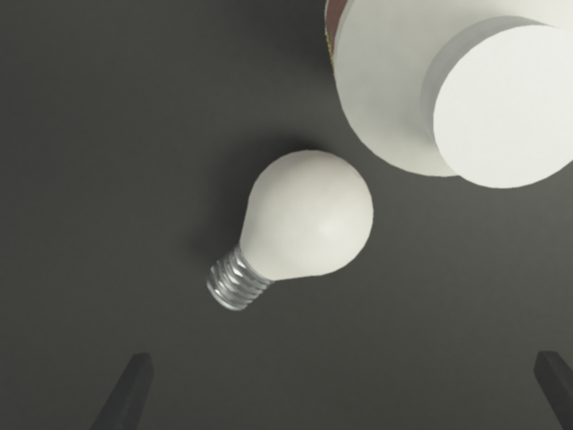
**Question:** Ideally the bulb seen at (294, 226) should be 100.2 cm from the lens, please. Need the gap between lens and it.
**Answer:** The range from the camera to the bulb seen at (294, 226) is 19.9 cm.

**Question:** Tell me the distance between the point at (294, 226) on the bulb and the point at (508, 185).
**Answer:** Straight-line distance, the point at (294, 226) on the bulb to the point at (508, 185): 10.8 cm.

